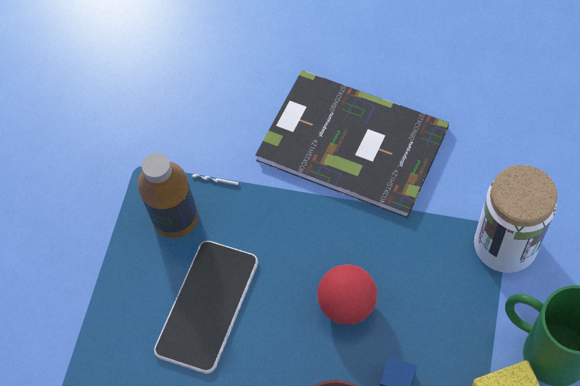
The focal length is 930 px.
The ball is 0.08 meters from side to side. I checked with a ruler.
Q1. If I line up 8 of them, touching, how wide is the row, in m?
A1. It works out to 0.64 meters.

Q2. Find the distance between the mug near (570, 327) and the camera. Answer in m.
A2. The depth is 1.29 meters.

